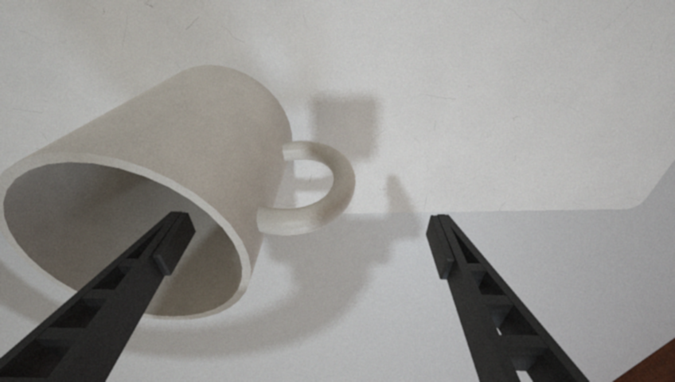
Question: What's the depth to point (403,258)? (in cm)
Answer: 23.6

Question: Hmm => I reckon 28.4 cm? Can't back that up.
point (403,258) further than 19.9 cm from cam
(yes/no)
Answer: Yes.

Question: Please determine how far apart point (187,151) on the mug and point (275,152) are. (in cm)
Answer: 5.1

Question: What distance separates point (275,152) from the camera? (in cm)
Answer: 13.7

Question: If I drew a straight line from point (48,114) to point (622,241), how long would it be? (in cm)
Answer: 39.8

